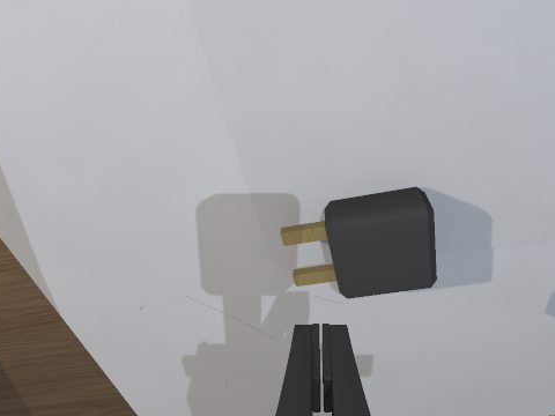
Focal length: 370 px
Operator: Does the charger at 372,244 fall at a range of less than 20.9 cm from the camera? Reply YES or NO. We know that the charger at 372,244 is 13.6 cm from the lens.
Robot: YES
